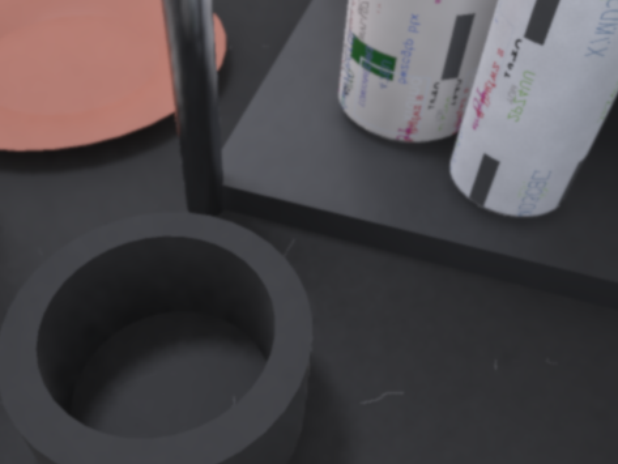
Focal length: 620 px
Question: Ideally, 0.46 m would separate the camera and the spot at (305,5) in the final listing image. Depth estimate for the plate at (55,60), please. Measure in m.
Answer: About 0.37 m.

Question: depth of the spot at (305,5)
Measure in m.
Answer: About 0.44 m.

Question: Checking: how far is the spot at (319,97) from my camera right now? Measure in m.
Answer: About 0.34 m.

